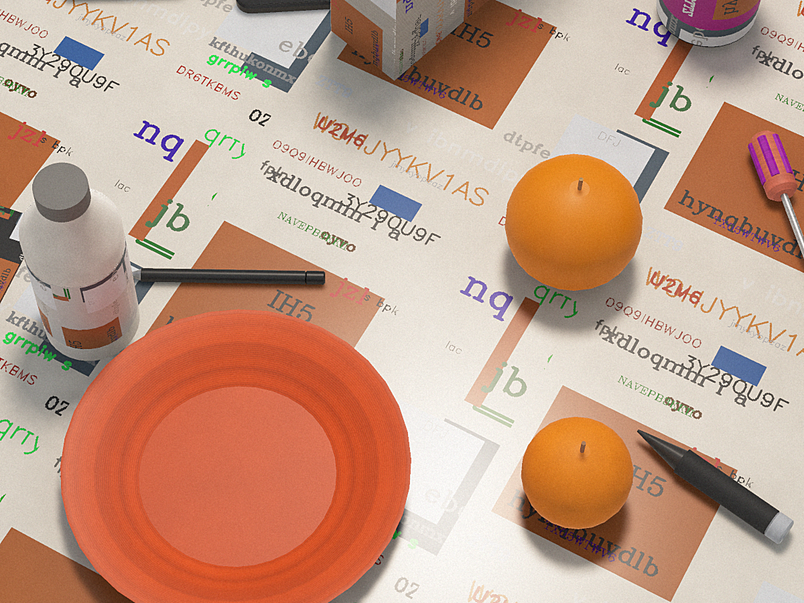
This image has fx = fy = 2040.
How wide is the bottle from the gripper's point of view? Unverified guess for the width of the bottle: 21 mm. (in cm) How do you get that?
Depth ≈ 113.5 cm
Opposite edges: (29, 274), (126, 248)
Size in the image = √((126 - 29)² + (274 - 248)²) = 100 px
Physical size = depth × size in the image / focal length = 113.5 × 100 / 2040 = 5.6 cm
